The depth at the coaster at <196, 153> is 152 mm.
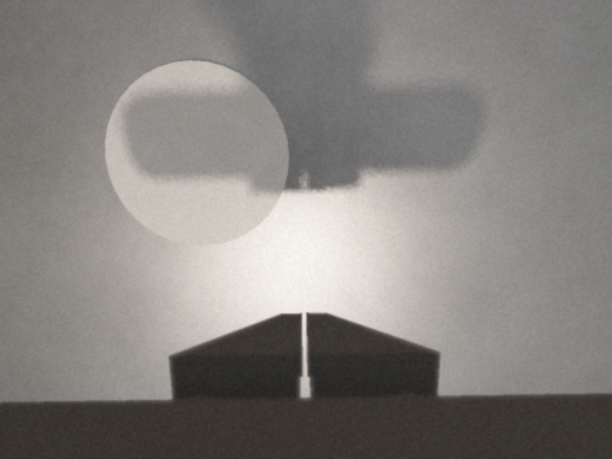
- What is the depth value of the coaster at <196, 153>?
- 152 mm
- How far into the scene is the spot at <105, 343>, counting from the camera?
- approx. 171 mm
